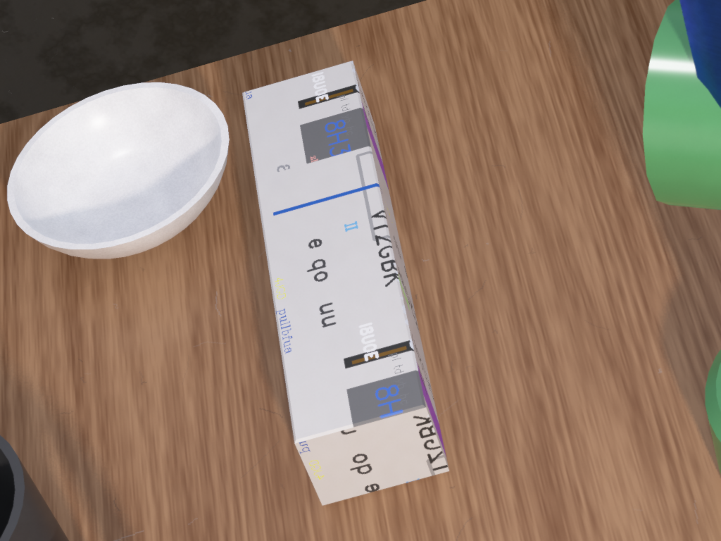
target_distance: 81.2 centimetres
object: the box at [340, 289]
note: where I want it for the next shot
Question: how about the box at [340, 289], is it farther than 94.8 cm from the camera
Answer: nope

